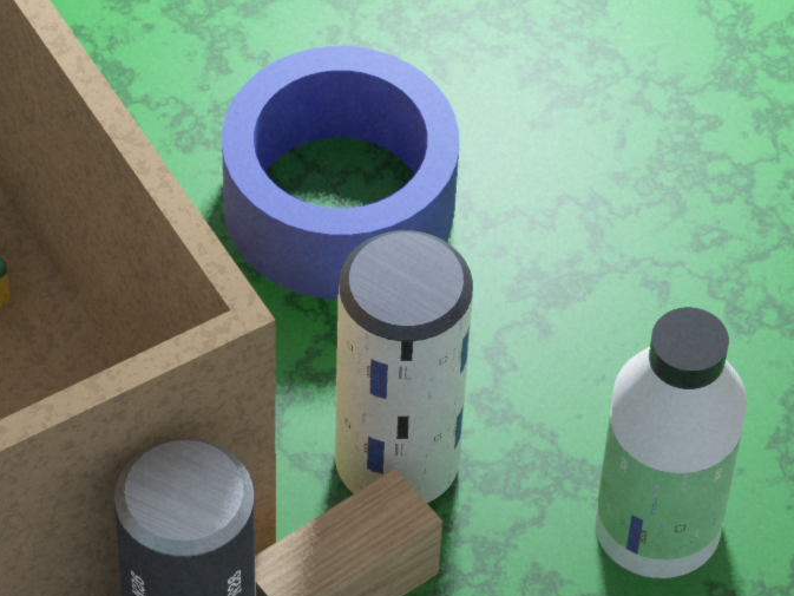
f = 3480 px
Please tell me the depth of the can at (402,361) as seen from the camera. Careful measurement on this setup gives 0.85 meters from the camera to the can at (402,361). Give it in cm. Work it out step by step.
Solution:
Depth = 85.0 cm (as stated)
Answer: 85.0 cm
